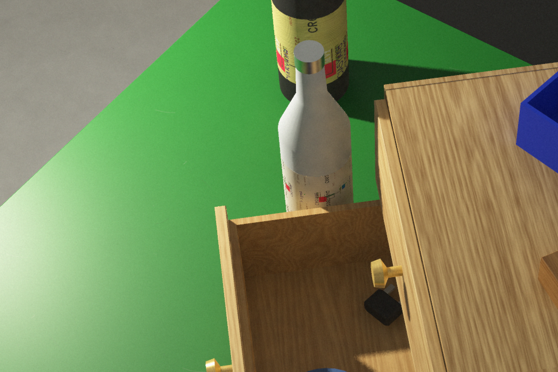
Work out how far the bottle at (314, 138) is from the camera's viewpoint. Roughly 4.6 ft from the viewpoint.
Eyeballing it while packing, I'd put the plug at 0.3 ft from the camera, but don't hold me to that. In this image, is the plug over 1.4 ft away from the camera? Yep
